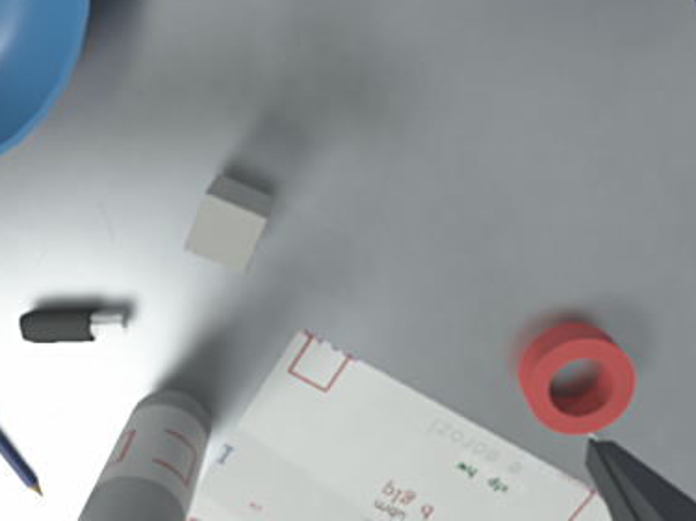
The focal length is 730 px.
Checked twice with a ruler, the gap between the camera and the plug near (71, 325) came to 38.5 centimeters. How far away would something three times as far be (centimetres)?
It works out to 115.5 centimeters.

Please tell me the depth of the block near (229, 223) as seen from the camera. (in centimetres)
It's 34.1 centimeters away.

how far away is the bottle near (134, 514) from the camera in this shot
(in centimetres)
Depth: 31.6 centimeters.

